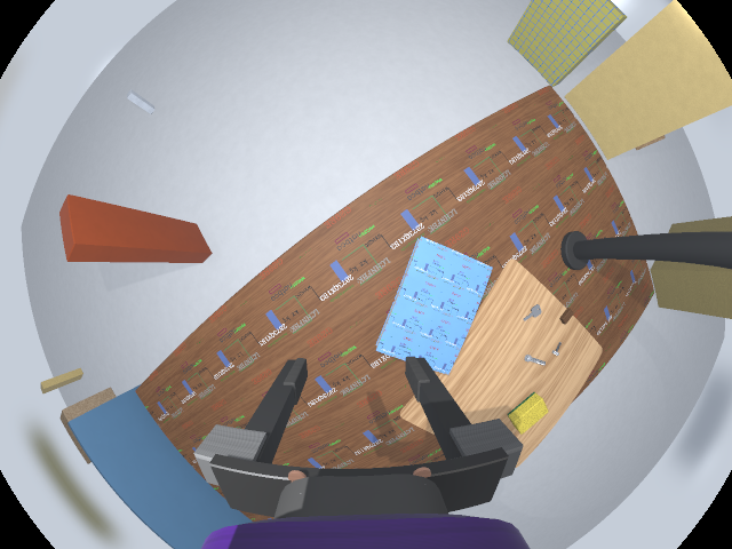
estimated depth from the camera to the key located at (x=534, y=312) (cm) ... 47.2
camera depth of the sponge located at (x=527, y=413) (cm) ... 44.1
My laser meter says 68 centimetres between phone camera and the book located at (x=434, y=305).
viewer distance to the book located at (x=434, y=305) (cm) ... 68
